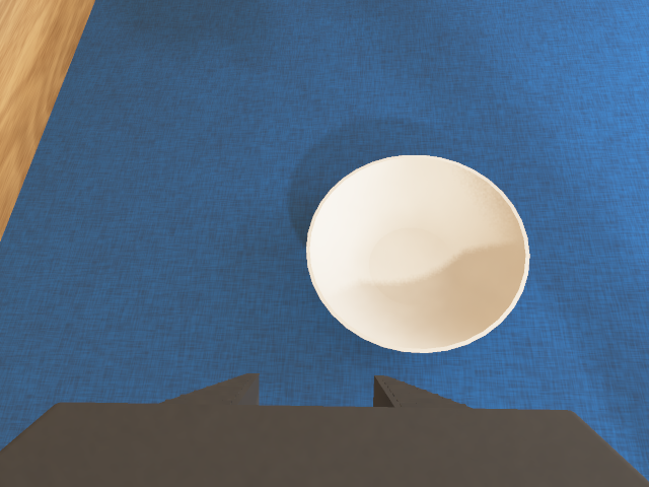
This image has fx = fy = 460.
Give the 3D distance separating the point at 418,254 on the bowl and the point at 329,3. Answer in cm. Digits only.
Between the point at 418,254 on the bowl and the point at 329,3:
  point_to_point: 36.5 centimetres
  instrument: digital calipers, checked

36.5

